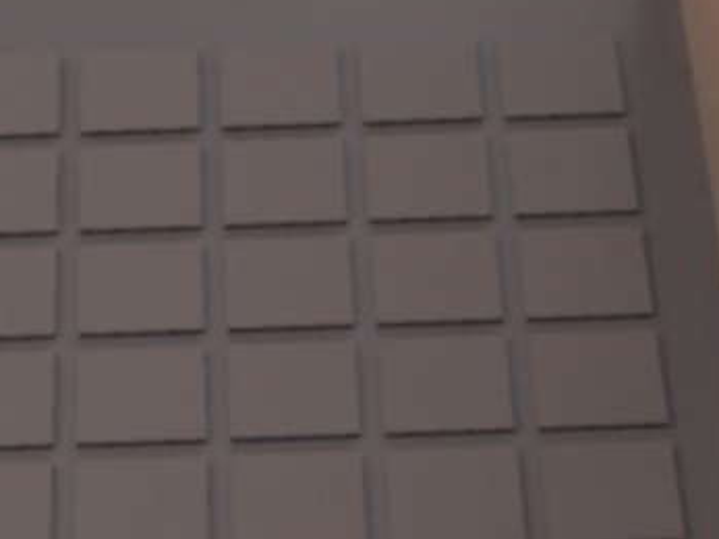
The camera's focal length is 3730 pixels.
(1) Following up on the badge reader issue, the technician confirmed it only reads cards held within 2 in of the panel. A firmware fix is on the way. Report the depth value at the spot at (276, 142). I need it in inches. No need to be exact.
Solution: 20 in
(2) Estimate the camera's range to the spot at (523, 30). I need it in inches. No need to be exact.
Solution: 20 in
